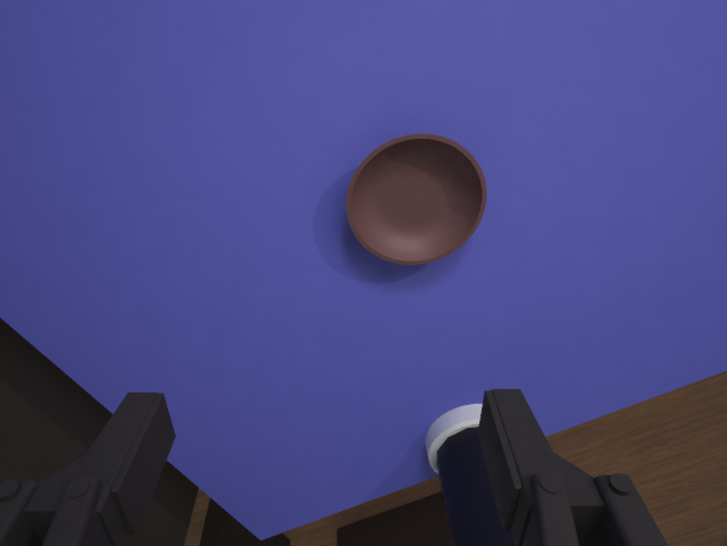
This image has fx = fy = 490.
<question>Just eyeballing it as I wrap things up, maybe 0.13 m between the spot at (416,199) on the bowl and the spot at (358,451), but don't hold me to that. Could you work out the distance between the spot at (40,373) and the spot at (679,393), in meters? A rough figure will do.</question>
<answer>~1.53 m.</answer>
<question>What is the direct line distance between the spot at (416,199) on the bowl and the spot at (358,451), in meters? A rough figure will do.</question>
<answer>~0.26 m.</answer>
